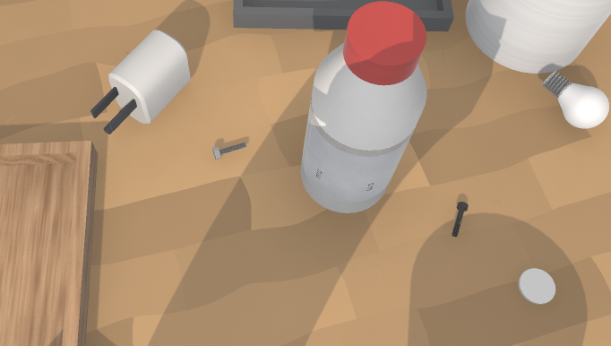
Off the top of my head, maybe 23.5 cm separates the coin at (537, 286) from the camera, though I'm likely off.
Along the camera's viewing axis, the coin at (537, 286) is 31.9 cm out.
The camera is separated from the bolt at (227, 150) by 33.7 cm.
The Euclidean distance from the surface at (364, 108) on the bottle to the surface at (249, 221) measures 10.6 cm.
